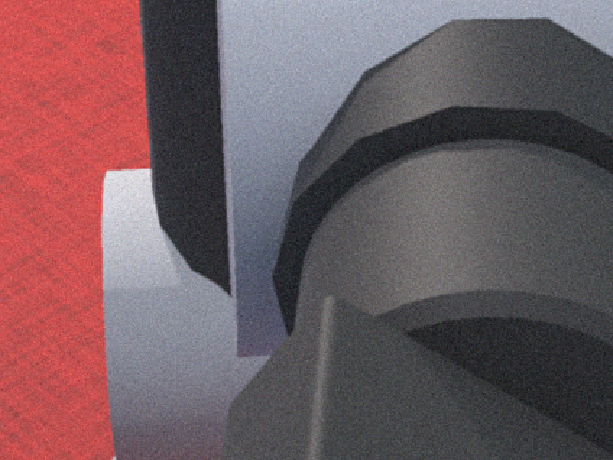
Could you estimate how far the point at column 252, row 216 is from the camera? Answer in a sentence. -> The point at column 252, row 216 sits 33.4 cm from the camera.
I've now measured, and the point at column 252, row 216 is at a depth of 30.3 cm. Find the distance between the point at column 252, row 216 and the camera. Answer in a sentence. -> The point at column 252, row 216 sits 30.3 cm from the camera.
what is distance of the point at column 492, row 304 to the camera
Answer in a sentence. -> The z-distance from the camera to the point at column 492, row 304 is 24.3 cm.
